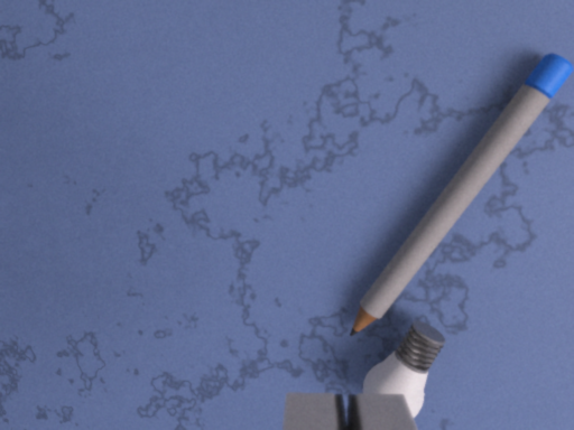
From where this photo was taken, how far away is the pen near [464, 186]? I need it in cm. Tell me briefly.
Approximately 14.8cm.
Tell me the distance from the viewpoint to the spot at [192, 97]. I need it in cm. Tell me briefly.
Close to 17.4cm.
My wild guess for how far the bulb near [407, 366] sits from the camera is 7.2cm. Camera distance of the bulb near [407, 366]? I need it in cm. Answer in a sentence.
The bulb near [407, 366] sits about 15.6cm away.
